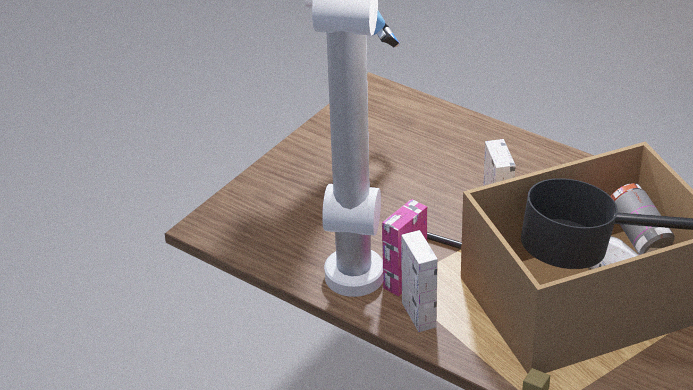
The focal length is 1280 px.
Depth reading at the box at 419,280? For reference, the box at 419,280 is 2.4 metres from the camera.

2.4 metres

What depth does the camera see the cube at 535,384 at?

About 2.32 metres

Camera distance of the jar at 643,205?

About 2.45 metres

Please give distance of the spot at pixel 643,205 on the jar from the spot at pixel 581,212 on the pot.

About 0.13 metres

